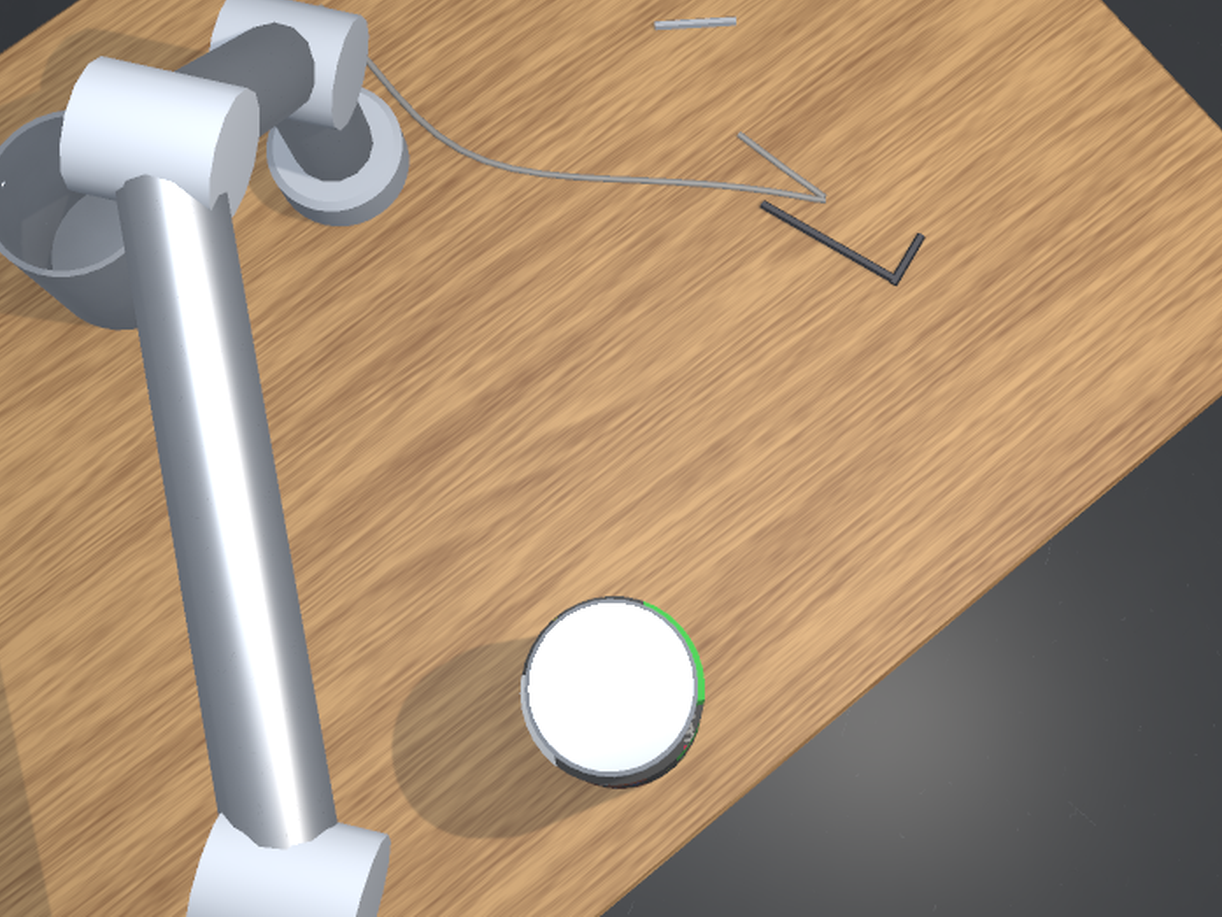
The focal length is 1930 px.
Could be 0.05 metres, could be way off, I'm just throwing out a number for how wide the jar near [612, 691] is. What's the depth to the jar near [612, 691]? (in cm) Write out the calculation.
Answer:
True span ≈ 7.8 cm
Opposite edges: (521, 692), (703, 692)
Span in pixels = 703 − 521 = 182 px
Depth = focal length × true span ÷ span in pixels = 1930 × 7.8 ÷ 182 = 82.7 cm
